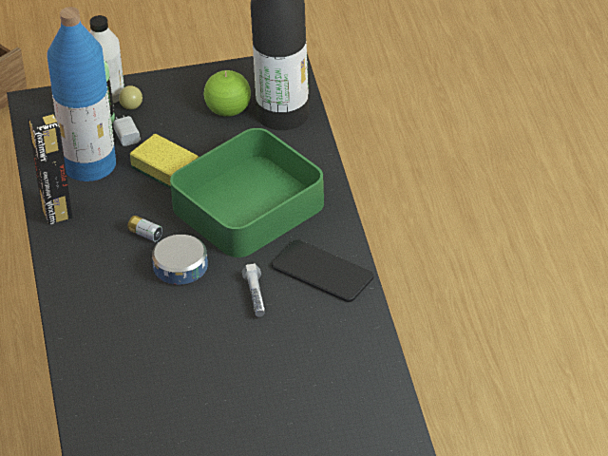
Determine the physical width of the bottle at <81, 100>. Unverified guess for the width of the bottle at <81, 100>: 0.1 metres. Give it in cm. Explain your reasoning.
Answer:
Depth ≈ 346.0 cm
Opposite edges: (53, 97), (106, 90)
Size in the image = √((106 − 53)² + (97 − 90)²) = 53 px
Focal length ≈ 2180 px
True size = depth × size in the image ÷ focal length = 346.0 × 53 ÷ 2180 = 8.4 cm
